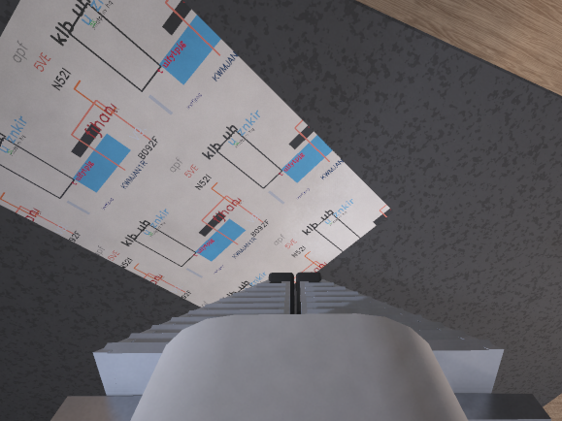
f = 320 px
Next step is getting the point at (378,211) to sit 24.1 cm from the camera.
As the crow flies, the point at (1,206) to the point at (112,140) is 10.9 cm.
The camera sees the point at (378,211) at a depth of 29.8 cm.
